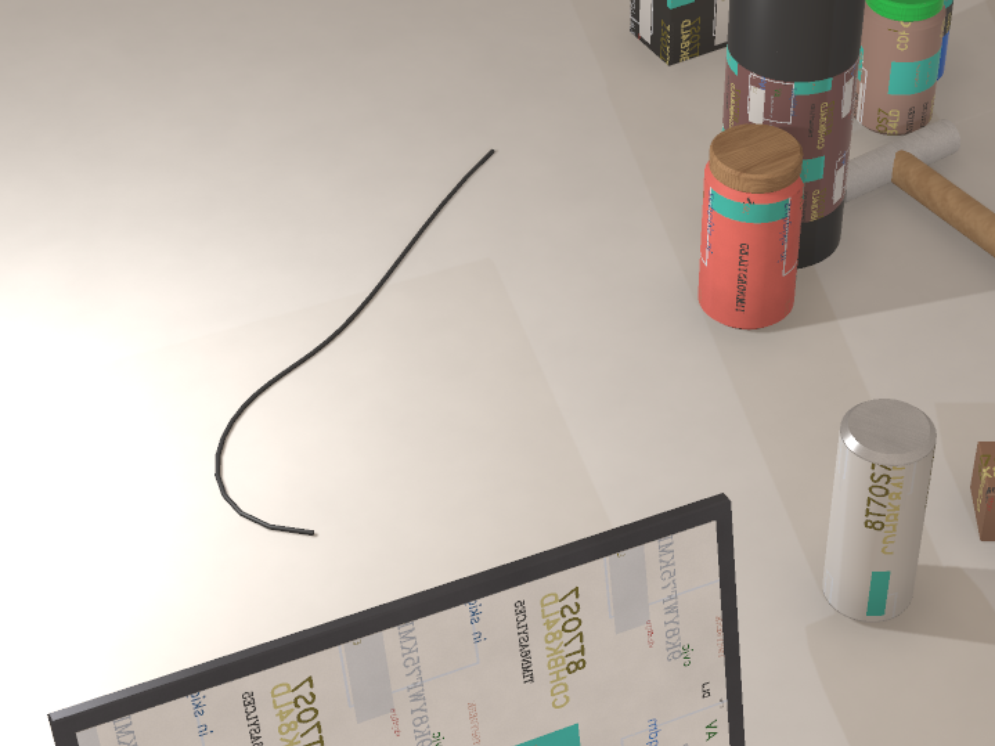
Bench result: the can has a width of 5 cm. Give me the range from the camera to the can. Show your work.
Actual span = 5.0 cm (from the question)
Opposite edges: (832, 503), (923, 516)
Apparent span = √((923 − 832)² + (516 − 503)²) = 92 px
Focal length ≈ 2200 px
Distance from the camera = focal length × actual span / apparent span = 2200 × 5.0 / 92 = 119.6 cm
